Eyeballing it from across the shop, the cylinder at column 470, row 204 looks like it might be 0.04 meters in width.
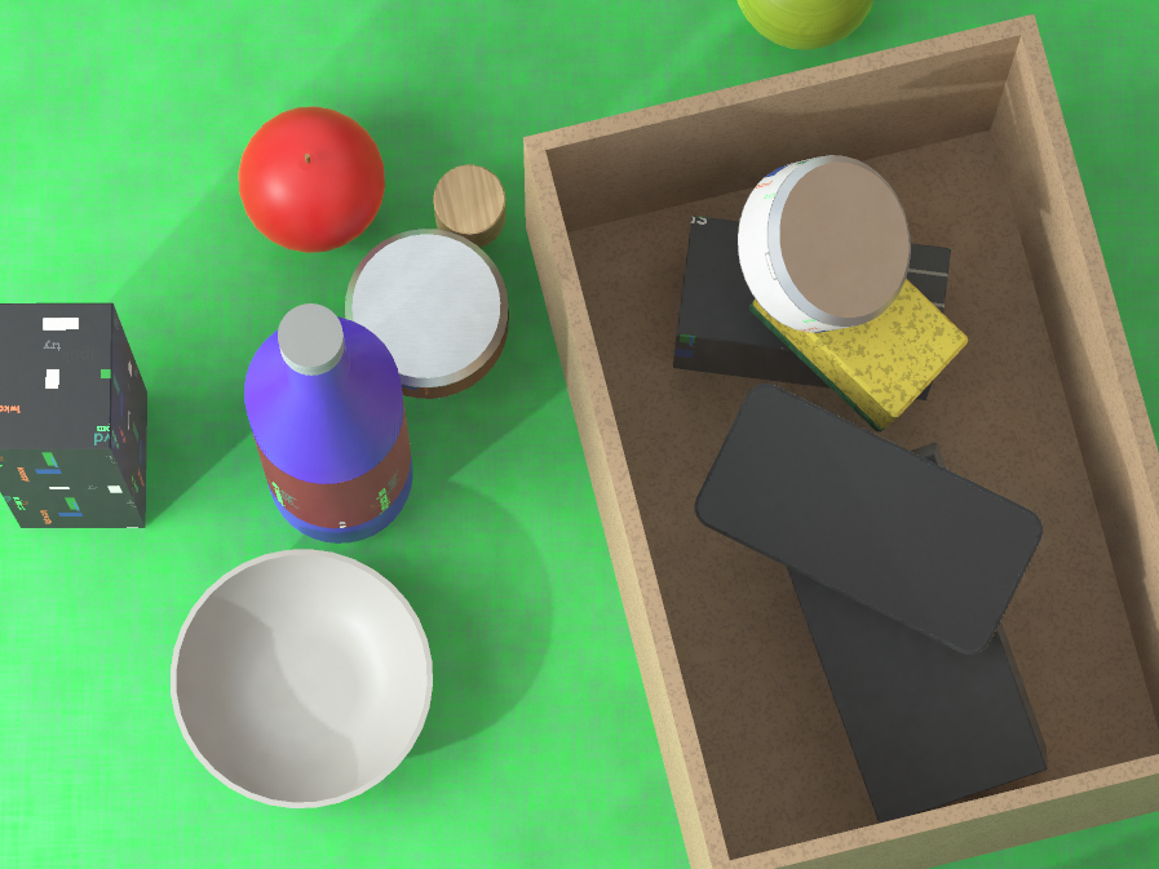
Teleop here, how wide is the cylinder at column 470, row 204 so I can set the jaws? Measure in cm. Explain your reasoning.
Depth ≈ 242.2 cm
Endpoints: (435, 187), (505, 217)
Apparent size = √((505 - 435)² + (217 - 187)²) = 76 px
Focal length ≈ 4640 px
Actual size = depth · apparent size / focal length = 242.2 · 76 / 4640 = 4.0 cm
